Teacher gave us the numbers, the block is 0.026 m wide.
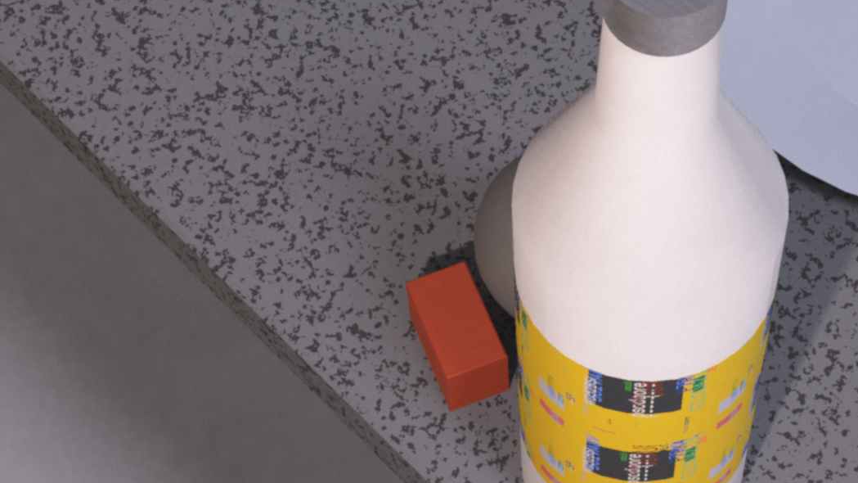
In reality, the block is 0.026 m wide.
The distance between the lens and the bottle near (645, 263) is 0.636 m.
